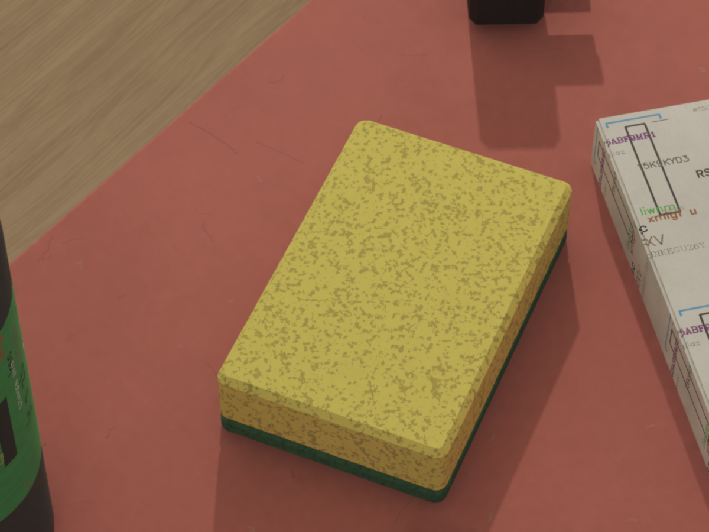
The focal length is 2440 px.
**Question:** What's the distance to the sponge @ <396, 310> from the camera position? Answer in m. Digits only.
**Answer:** 0.748

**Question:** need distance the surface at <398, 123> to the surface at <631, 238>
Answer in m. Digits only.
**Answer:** 0.097

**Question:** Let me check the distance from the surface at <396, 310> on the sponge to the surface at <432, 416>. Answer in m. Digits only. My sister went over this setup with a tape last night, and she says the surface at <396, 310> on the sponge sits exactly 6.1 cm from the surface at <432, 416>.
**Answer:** 0.061

